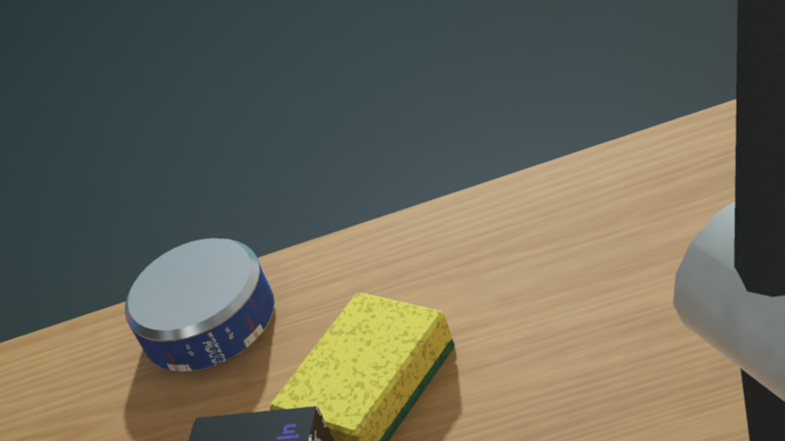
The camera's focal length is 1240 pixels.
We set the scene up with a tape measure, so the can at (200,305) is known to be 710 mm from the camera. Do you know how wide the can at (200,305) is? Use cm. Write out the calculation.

Depth: about 71.0 cm (your figure)
Opposite edges: (136, 337), (264, 273)
Size in the image = sqrt((264 - 136)^2 + (337 - 273)^2) = 143 px
True size = depth * size in the image / focal length = 71.0 * 143 / 1240 = 8.2 cm
